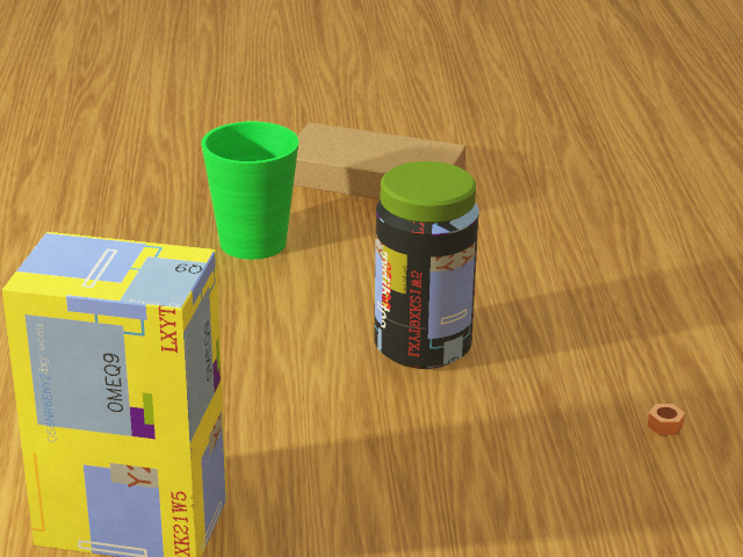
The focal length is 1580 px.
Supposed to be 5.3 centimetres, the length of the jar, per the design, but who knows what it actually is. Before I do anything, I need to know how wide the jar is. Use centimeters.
It's about 6.3 centimetres across.

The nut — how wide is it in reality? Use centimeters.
My estimate is 2.1 centimetres.

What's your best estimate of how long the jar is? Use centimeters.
around 13.2 centimetres

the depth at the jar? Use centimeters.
I'd estimate 97.4 centimetres.

